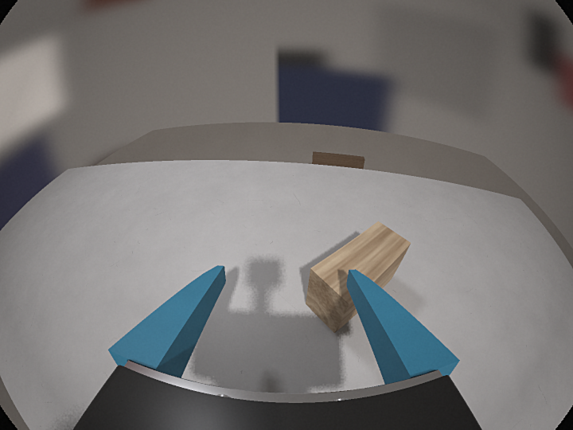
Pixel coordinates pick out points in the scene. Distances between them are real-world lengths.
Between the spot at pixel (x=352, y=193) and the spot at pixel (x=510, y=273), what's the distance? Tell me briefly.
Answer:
~33.2 cm
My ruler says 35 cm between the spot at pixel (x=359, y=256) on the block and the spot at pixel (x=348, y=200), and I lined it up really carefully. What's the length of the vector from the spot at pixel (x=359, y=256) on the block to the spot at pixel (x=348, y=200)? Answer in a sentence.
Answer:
The stated value is 35 cm.
